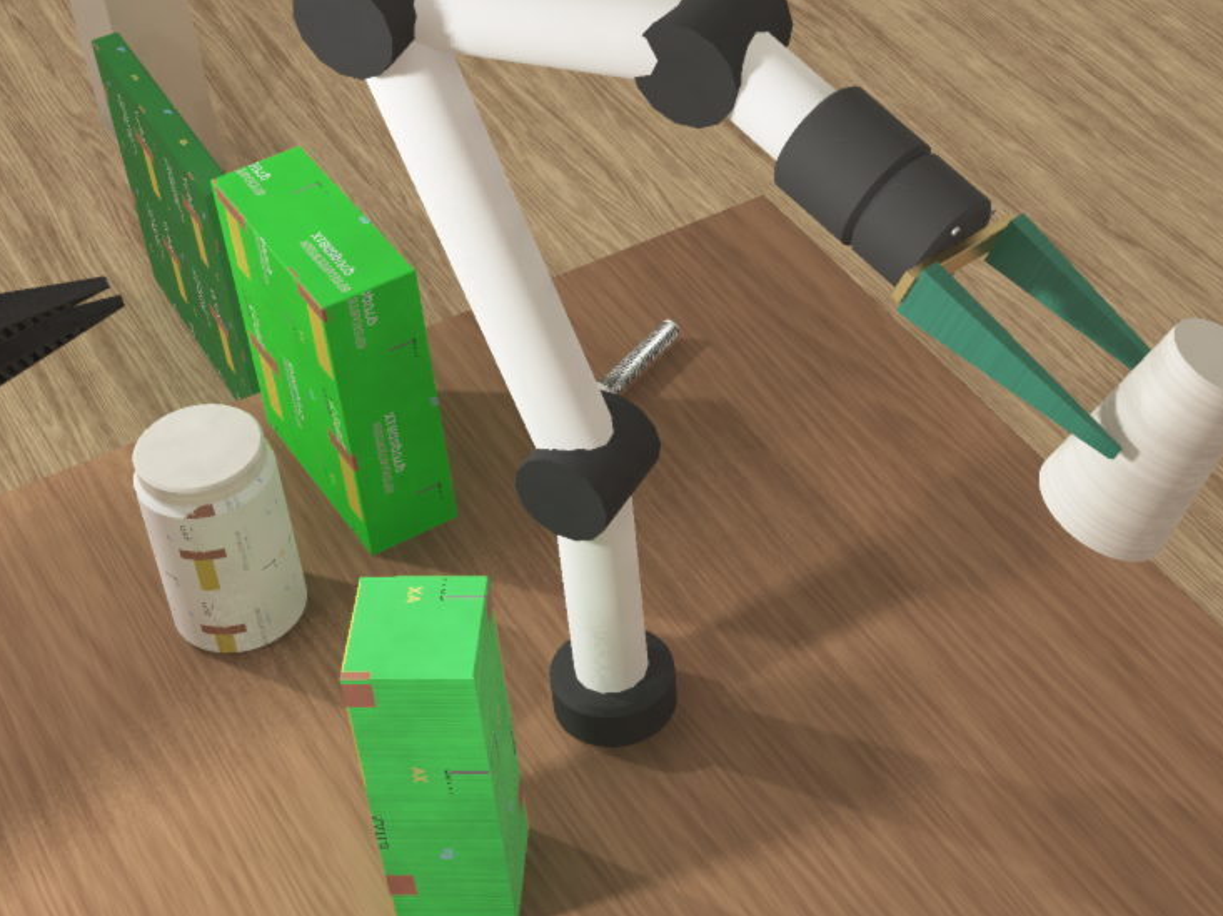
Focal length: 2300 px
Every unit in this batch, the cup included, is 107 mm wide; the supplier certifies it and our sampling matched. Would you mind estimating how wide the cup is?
107 mm
